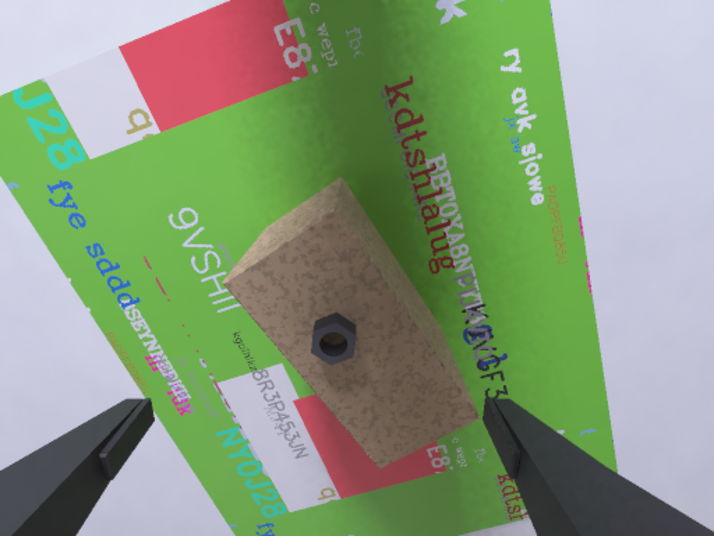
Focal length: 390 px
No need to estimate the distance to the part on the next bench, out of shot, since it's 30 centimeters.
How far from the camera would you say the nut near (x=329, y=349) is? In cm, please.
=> Roughly 15.1 centimeters.
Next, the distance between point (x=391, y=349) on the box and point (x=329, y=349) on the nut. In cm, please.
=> Roughly 2.5 centimeters.
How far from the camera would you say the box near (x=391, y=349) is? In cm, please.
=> Roughly 15.6 centimeters.
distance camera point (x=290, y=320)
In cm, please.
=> Roughly 15.1 centimeters.
